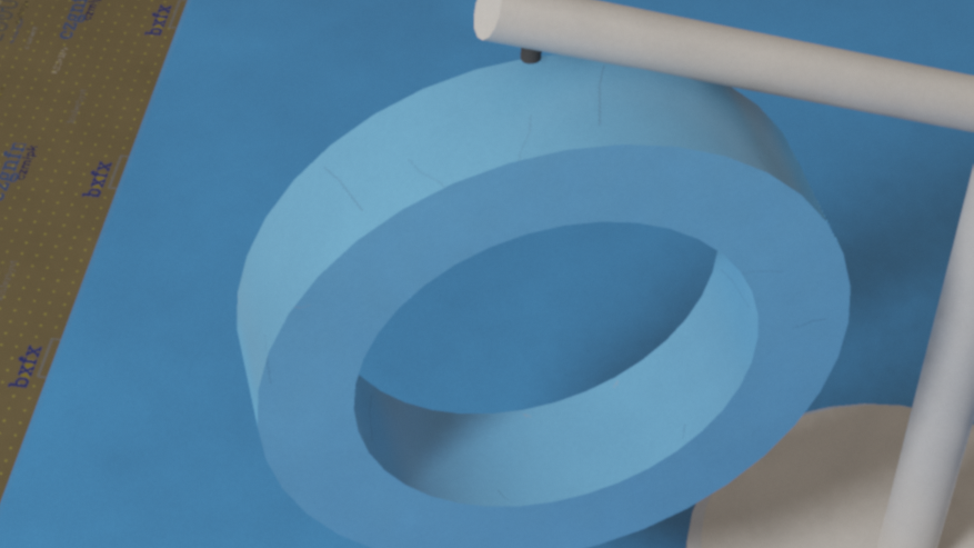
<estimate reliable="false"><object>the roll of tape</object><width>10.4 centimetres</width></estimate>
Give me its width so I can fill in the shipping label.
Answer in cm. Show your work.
Distance from the camera ≈ 38.9 cm
Opposite edges: (248, 376), (834, 235)
Apparent size = √((834 - 248)² + (376 - 235)²) = 603 px
Focal length ≈ 2190 px
Physical size = distance from the camera · apparent size / focal length = 38.9 · 603 / 2190 = 10.7 cm
